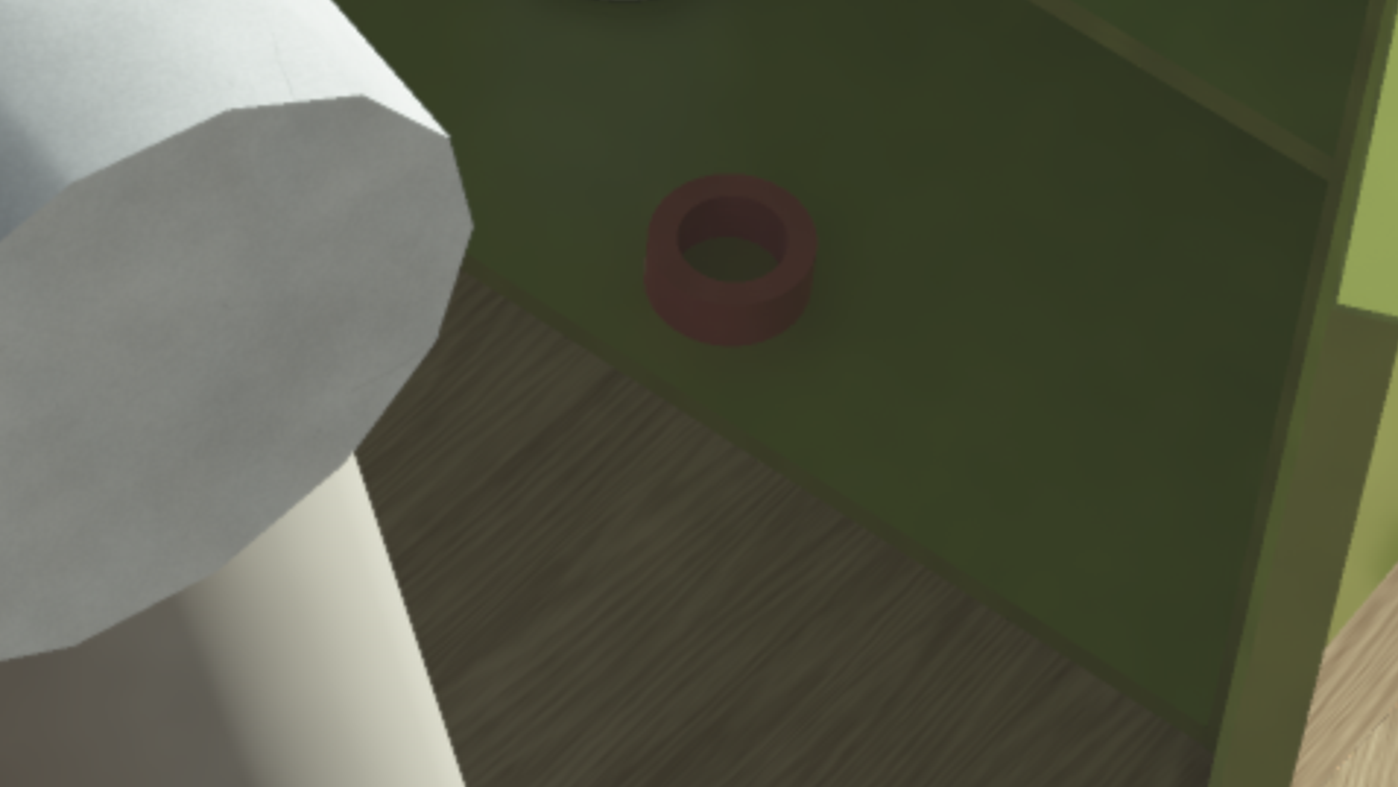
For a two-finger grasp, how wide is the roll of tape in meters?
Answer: 0.05
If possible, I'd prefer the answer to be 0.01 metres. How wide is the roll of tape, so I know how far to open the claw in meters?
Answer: 0.05
